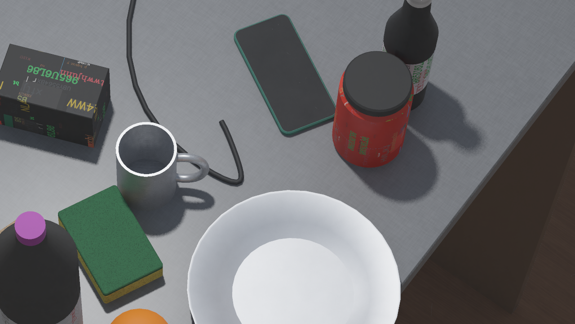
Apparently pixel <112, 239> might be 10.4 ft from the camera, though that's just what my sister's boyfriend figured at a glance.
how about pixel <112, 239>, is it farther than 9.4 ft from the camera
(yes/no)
No

